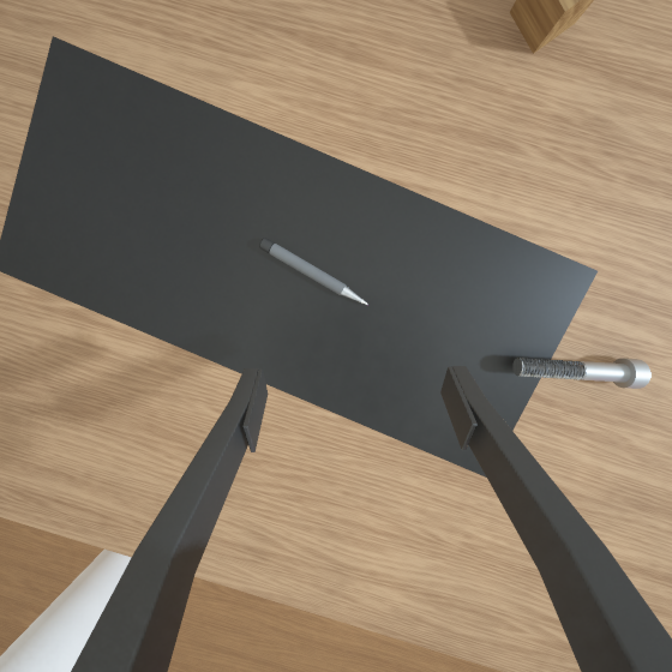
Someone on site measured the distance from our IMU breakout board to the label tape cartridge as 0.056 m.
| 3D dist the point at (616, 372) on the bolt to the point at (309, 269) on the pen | 0.265 m |
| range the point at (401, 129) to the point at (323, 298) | 0.153 m |
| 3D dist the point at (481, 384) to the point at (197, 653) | 1.839 m |
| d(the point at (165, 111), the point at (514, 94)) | 0.287 m |
